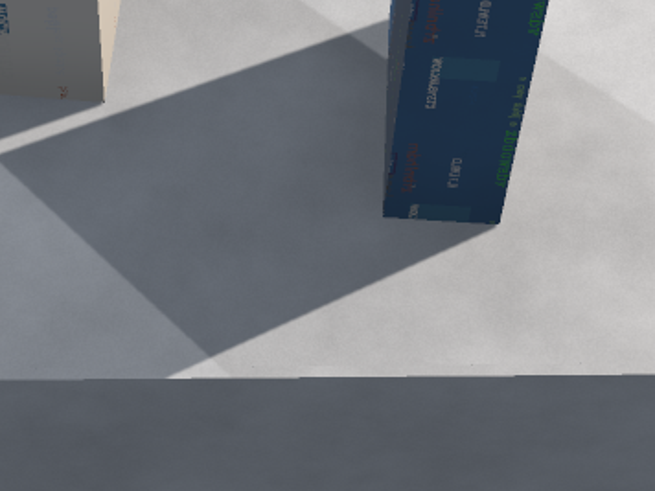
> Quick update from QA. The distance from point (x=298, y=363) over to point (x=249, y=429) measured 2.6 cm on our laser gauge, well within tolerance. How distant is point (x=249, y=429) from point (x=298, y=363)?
2.6 cm
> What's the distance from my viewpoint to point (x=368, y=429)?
Around 45.8 cm
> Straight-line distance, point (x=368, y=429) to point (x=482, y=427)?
Around 2.6 cm
